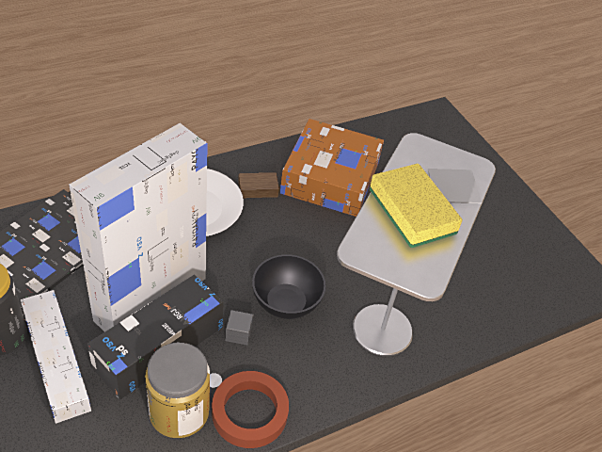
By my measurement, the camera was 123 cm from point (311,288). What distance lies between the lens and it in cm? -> 123
